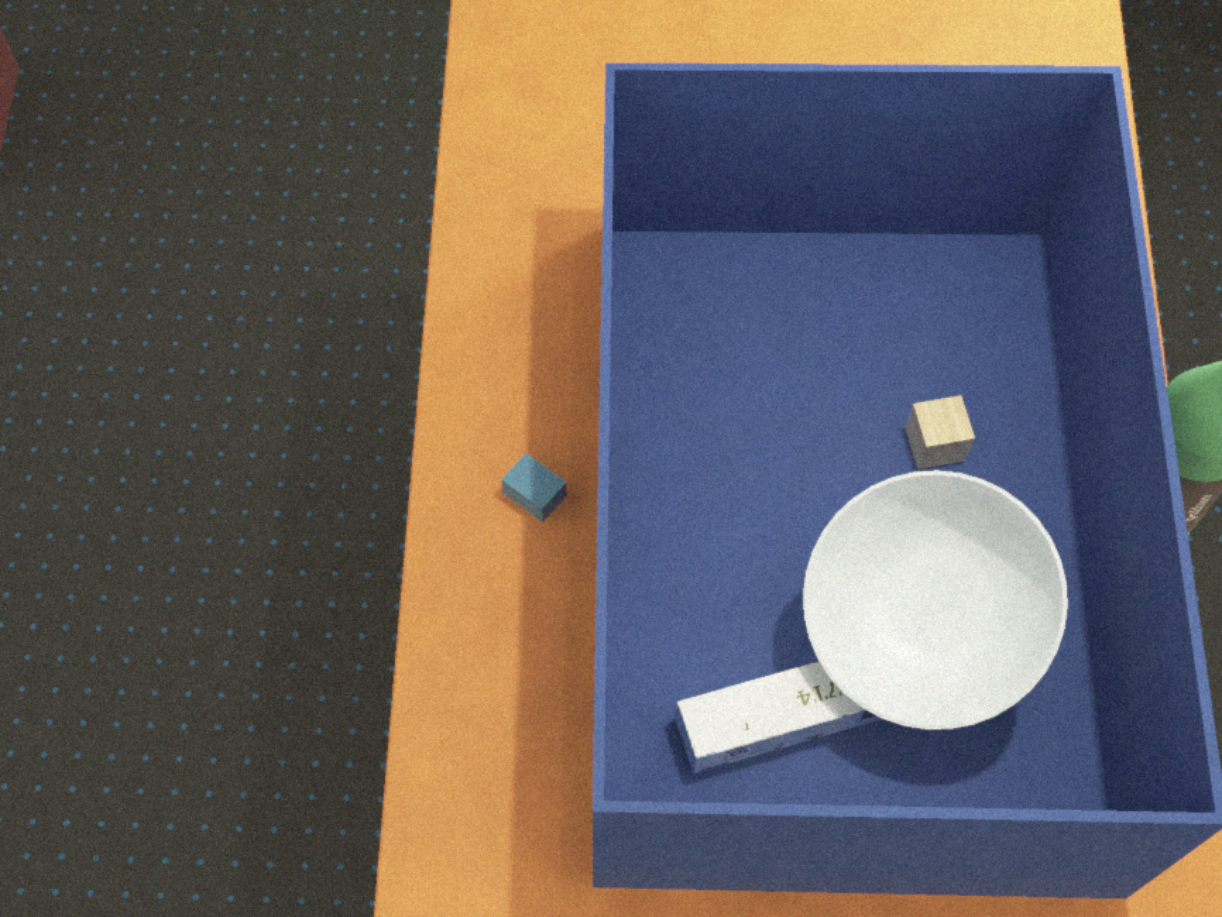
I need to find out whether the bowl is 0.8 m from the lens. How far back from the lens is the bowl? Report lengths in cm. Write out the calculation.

Actual size ≈ 19.0 cm
Opposite edges: (803, 600), (1066, 600)
Apparent size = 1066 - 803 = 263 px
Focal length ≈ 1660 px
Distance = focal length * actual size / apparent size = 1660 * 19.0 / 263 = 119.9 cm
